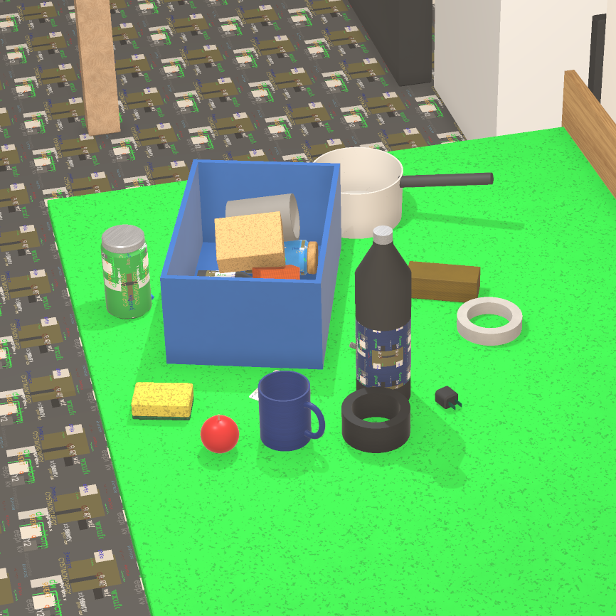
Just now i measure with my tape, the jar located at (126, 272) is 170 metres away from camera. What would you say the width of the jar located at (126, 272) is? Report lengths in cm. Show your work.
170 metres can't be right, so I'll go by the picture.
Distance from the camera ≈ 338.4 cm
Edge pixels: (103, 274), (148, 269)
Size in pixels = √((148 − 103)² + (274 − 269)²) = 45 px
Focal length ≈ 2000 px
Actual size = distance from the camera × size in pixels ÷ focal length = 338.4 × 45 ÷ 2000 = 7.6 cm
